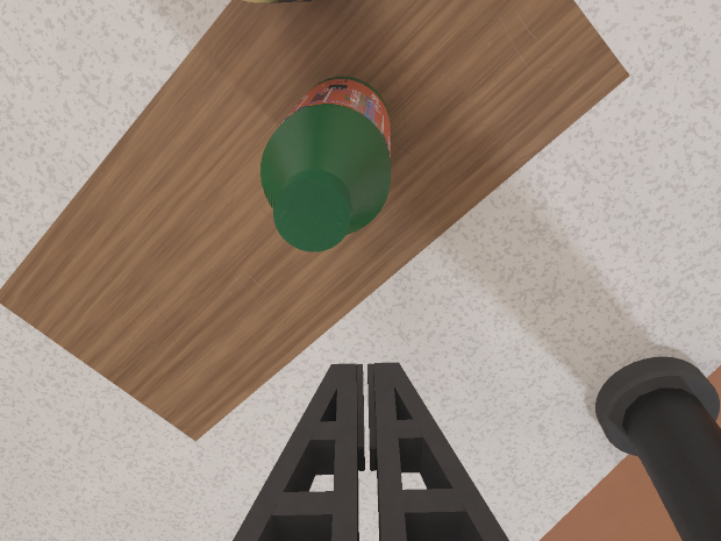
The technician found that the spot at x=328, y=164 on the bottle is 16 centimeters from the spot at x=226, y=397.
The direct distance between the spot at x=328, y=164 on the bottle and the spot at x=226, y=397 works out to 16 centimeters.
